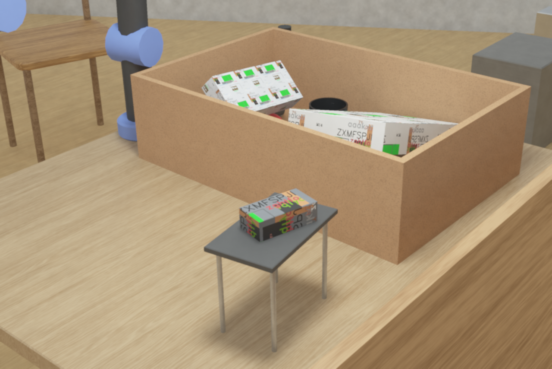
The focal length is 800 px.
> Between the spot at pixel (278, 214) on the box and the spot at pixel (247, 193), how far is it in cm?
roughly 38 centimetres
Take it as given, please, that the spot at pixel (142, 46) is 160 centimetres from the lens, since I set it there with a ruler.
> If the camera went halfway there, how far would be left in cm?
80 centimetres
